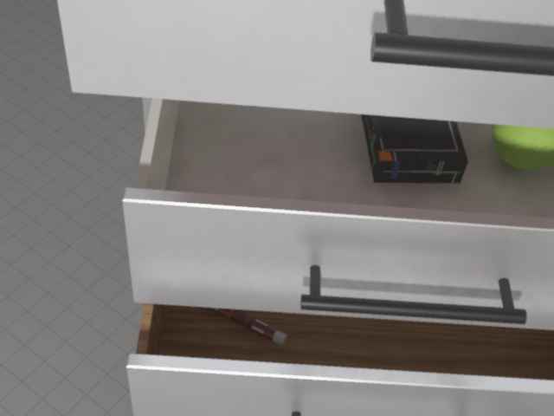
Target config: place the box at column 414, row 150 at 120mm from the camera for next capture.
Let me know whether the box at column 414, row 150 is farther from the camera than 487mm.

Yes

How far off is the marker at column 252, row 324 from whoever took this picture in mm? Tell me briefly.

About 758mm.

